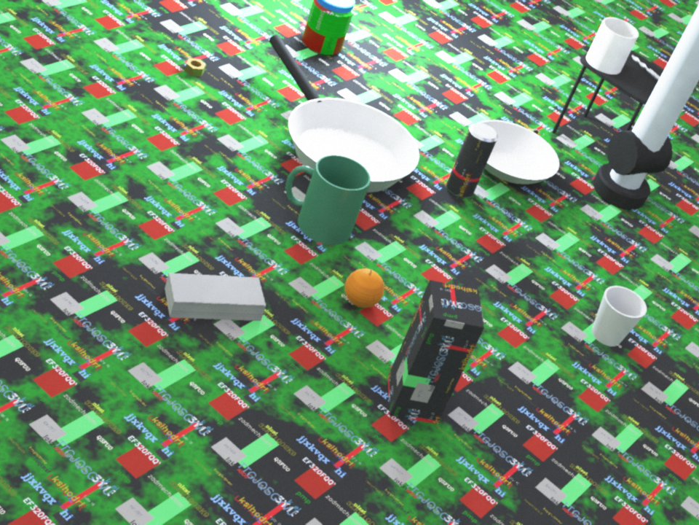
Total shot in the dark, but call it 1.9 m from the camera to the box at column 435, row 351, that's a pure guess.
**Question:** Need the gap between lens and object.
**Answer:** Approximately 1.64 m

